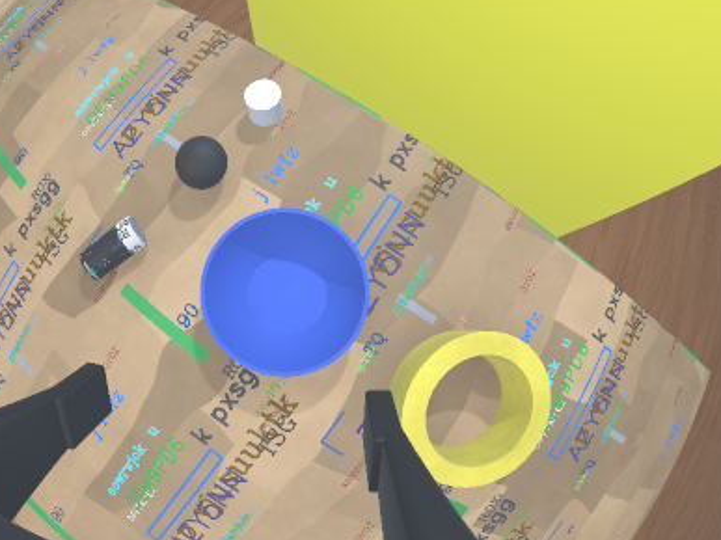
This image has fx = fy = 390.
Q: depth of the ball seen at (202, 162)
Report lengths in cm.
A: 24.5 centimetres.
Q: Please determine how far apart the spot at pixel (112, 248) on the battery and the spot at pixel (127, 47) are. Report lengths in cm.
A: 20.8 centimetres.
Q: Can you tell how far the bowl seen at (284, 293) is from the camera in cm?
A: 27.4 centimetres.
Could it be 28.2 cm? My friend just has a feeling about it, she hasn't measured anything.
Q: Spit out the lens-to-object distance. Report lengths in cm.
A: 27.4 centimetres.
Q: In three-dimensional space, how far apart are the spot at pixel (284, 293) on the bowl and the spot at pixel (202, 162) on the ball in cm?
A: 10.7 centimetres.
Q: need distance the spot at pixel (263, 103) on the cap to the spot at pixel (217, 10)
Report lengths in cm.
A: 122.3 centimetres.
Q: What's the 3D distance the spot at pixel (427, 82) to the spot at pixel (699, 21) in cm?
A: 54.3 centimetres.
